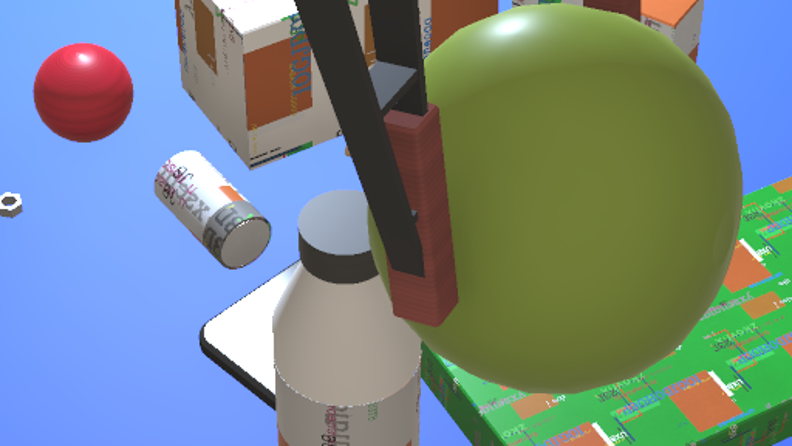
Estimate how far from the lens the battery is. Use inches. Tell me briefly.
Somewhere near 32.9 inches.
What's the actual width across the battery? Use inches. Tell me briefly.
1 inch or so.
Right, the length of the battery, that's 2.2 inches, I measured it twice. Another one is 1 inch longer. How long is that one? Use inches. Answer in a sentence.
It works out to 3.2 inches.
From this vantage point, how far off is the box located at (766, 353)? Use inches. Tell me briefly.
31.1 inches.
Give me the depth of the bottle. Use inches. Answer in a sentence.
The camera is 26.7 inches from the bottle.
